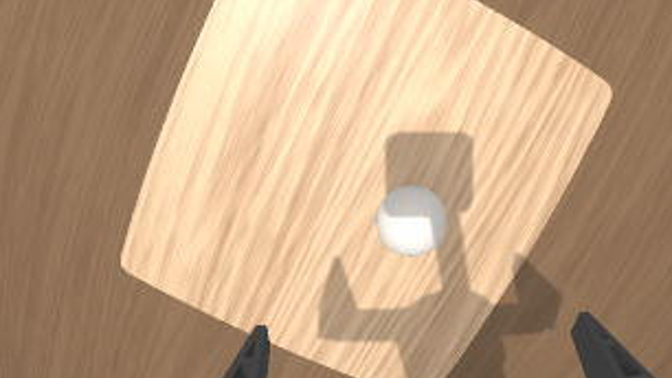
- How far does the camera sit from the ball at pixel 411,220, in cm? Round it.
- Roughly 24 centimeters
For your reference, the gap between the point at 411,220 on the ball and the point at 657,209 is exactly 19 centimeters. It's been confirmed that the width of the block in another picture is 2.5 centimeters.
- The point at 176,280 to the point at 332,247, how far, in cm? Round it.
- Roughly 11 centimeters
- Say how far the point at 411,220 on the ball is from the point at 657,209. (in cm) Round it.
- 19 centimeters
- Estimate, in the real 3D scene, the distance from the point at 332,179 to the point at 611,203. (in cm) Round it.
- Roughly 19 centimeters
